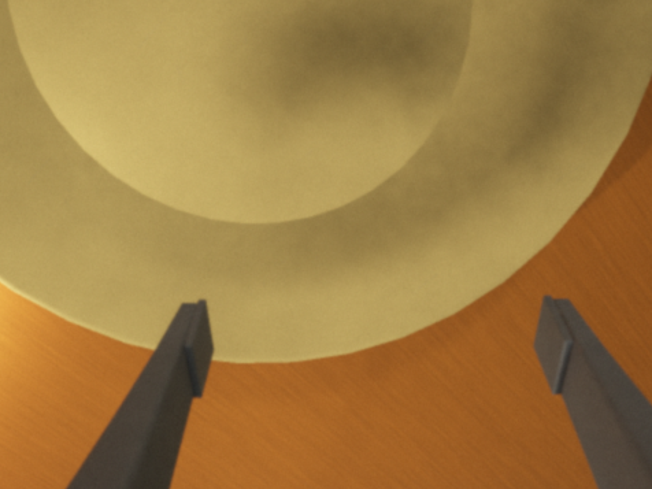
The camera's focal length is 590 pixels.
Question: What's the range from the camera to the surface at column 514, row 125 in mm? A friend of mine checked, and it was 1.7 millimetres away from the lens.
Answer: 1.7 millimetres can't be right. It looks like about 205 millimetres.

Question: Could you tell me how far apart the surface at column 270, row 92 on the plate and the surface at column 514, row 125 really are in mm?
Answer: 86 millimetres

